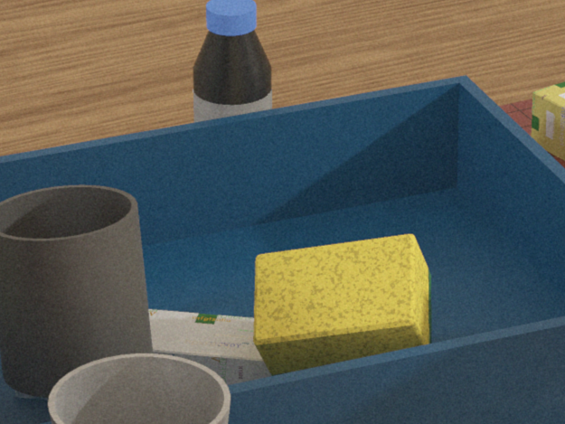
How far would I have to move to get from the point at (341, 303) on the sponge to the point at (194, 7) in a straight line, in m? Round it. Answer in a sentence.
It comes to 2.6 m.
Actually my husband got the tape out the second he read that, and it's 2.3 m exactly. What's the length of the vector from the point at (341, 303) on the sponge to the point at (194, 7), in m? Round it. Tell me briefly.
Straight line: 2.3 m.
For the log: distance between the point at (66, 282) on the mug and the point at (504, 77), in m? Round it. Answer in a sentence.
I get 2.2 m.
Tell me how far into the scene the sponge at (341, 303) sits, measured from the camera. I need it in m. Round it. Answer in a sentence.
The camera is 1.4 m from the sponge at (341, 303).
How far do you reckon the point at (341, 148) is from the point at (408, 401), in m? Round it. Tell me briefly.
0.3 m
